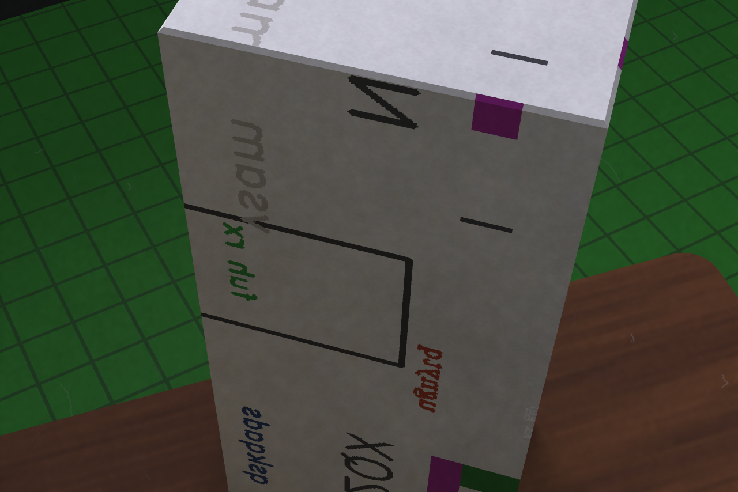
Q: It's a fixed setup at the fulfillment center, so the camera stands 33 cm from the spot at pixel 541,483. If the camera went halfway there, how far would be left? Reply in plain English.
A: That comes to 16.5 cm.
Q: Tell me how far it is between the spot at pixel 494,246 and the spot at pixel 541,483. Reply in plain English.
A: It comes to 16.5 cm.
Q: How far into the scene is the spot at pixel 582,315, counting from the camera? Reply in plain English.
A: The camera is 37 cm from the spot at pixel 582,315.
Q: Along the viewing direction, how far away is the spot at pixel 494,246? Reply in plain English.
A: That's 18.3 cm.
